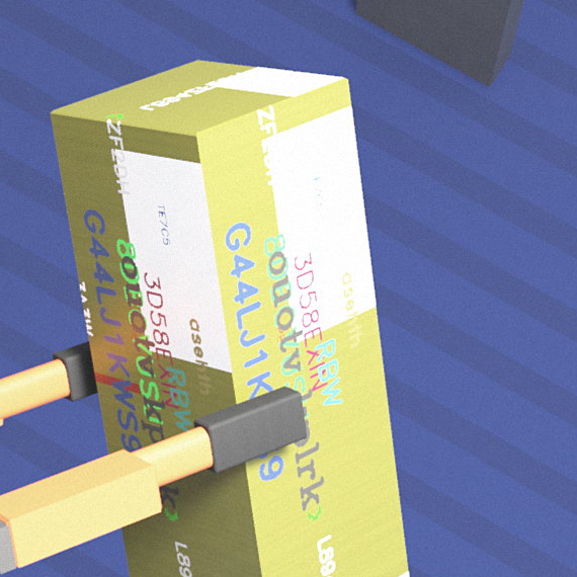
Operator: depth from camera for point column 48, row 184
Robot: 69.6 inches.
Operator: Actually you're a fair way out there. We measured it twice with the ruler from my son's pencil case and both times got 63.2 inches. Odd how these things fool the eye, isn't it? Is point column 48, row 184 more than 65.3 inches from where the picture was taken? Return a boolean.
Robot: false
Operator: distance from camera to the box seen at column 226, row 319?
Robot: 24.9 inches from the camera.
